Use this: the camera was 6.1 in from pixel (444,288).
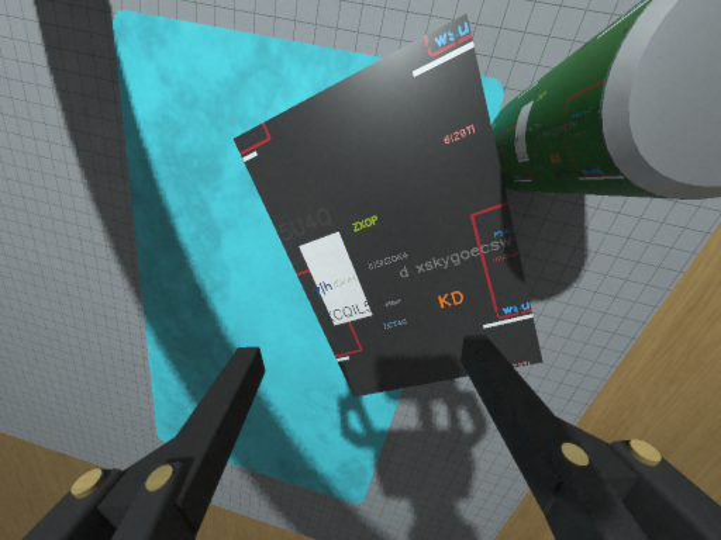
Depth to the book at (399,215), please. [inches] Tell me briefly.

Relative to the camera, the book at (399,215) sits at a depth of 5.7 in.

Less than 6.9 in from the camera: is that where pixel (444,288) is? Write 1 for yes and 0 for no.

1

